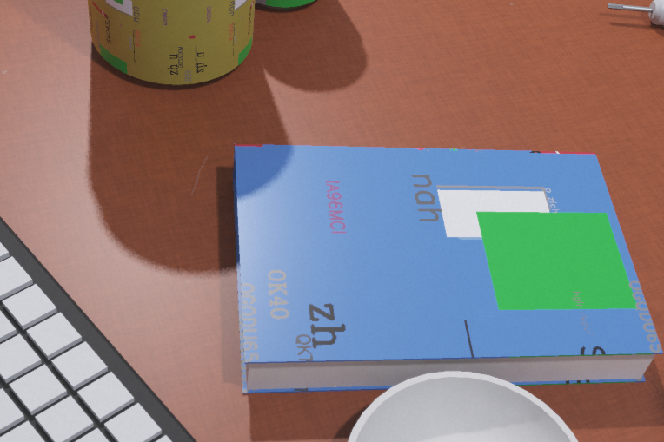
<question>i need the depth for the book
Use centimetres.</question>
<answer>It's 48.1 centimeters away.</answer>
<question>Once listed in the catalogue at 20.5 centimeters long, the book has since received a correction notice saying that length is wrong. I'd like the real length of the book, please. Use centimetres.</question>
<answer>Roughly 19.1 centimeters.</answer>
